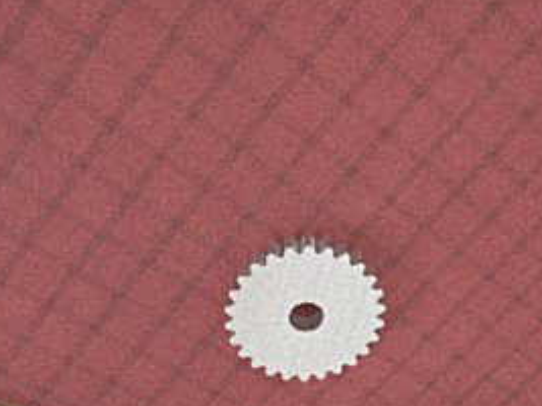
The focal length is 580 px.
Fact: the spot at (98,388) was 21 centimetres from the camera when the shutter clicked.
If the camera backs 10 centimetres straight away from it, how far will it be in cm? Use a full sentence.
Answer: That comes to 31 centimetres.
